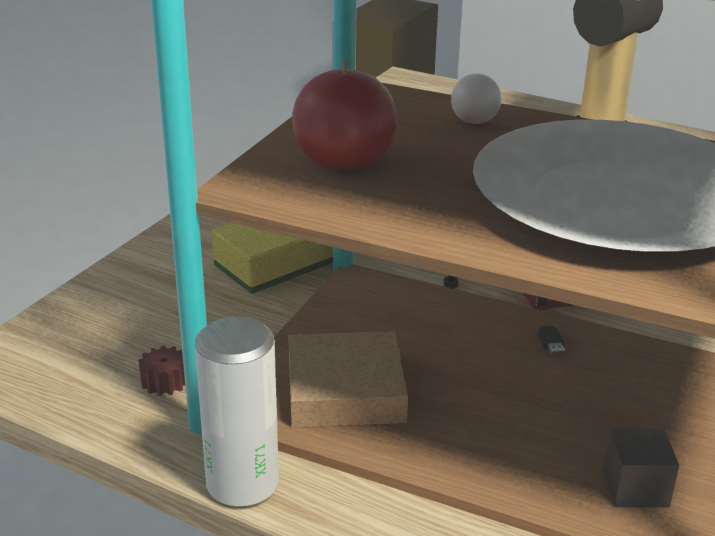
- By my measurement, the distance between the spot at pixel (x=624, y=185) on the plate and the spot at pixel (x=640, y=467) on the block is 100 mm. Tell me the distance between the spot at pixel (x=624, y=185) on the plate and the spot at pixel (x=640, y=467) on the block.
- 100 mm.
